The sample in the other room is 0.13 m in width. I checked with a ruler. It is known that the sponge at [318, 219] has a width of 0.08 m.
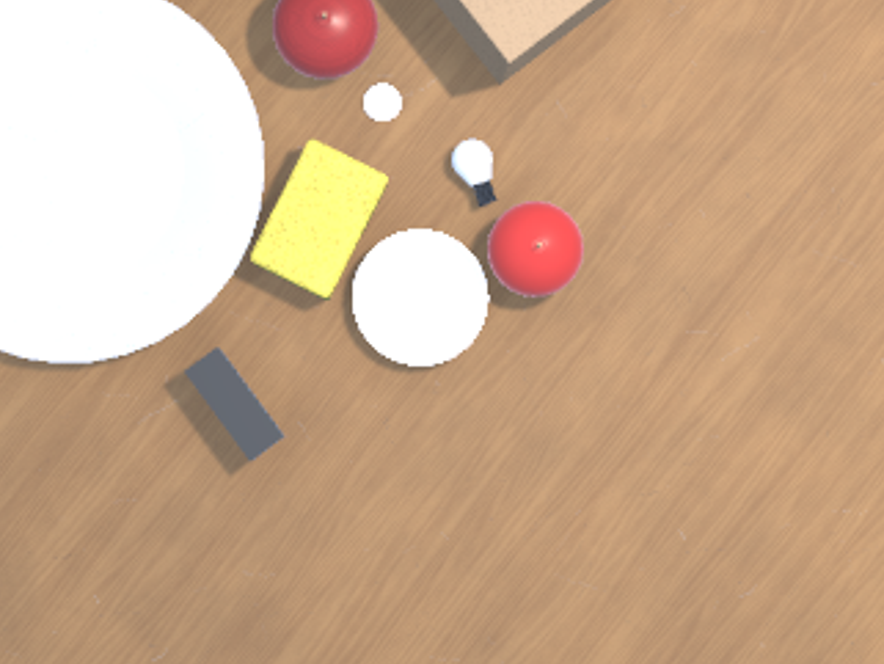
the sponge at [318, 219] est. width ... 0.08 m
